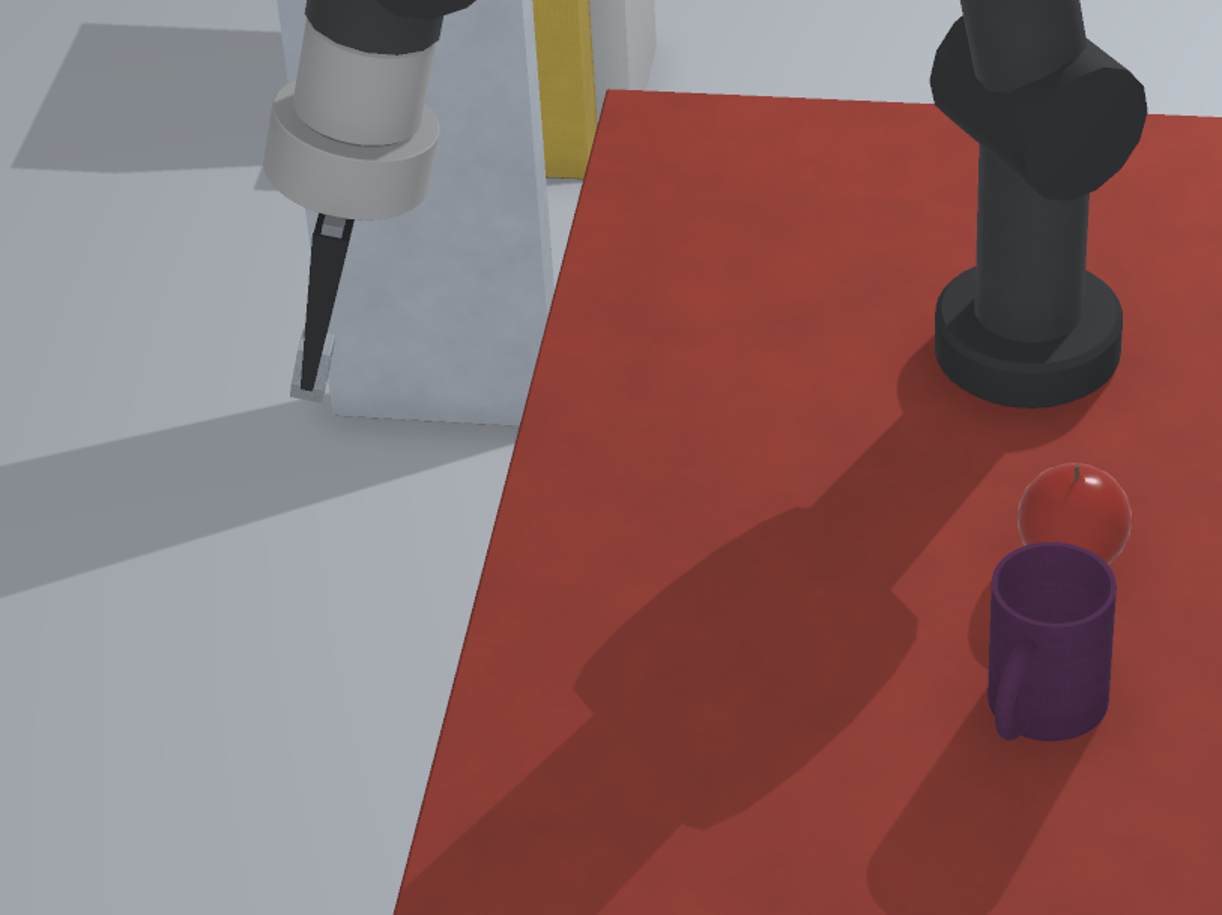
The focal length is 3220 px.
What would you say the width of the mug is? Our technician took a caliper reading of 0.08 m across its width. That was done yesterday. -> 0.08 m
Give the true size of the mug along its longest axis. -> approx. 0.13 m
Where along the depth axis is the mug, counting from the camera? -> approx. 2.1 m
